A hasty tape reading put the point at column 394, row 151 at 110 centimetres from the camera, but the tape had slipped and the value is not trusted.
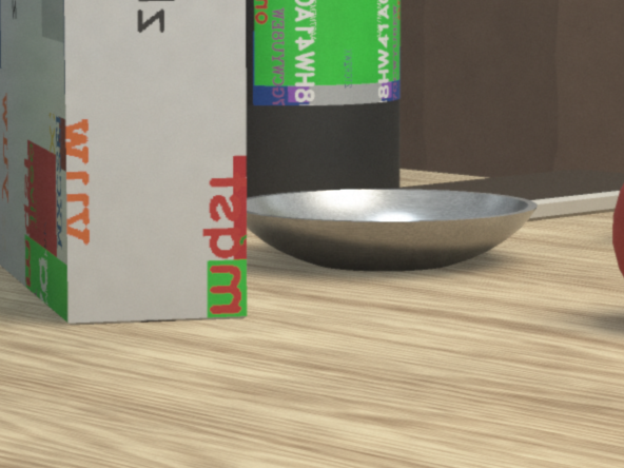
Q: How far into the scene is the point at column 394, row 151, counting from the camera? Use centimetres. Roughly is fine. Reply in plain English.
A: Estimated at 122 centimetres.
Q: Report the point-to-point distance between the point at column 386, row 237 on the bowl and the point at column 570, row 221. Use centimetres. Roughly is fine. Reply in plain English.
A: 19 centimetres or so.
